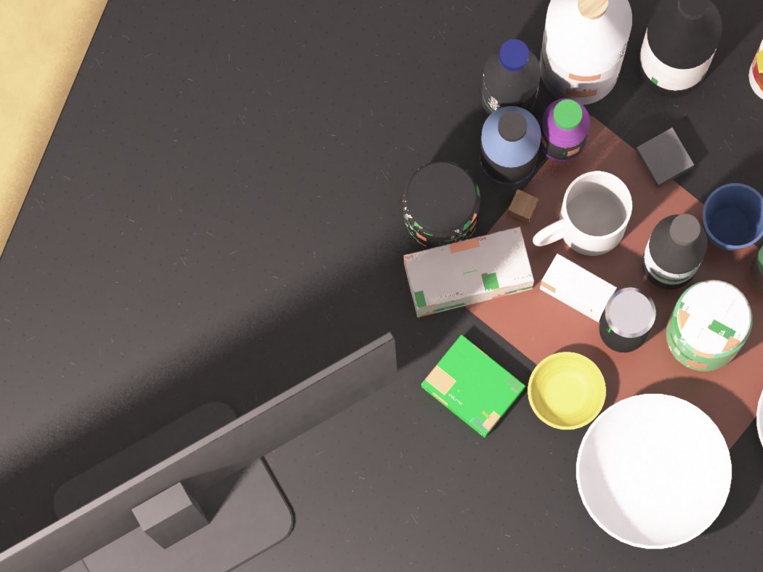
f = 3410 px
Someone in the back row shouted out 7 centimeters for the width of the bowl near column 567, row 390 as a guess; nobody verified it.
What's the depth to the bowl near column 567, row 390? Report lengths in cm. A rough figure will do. It's roughly 367 centimeters from the lens.
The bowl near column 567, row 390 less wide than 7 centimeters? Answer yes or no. no
